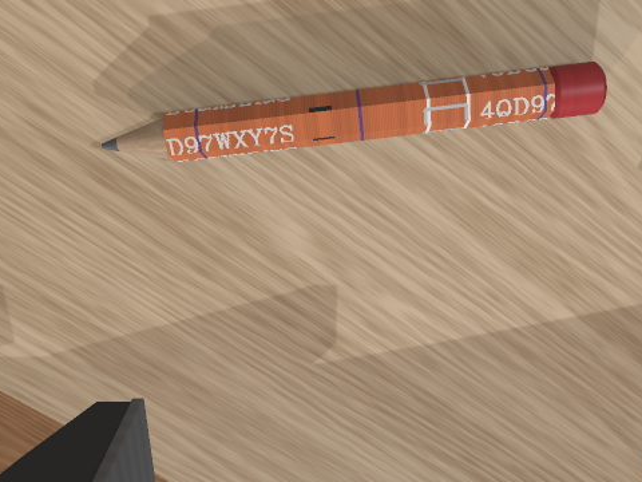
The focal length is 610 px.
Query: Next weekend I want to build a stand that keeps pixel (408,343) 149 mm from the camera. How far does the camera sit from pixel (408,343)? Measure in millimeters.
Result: 154 mm
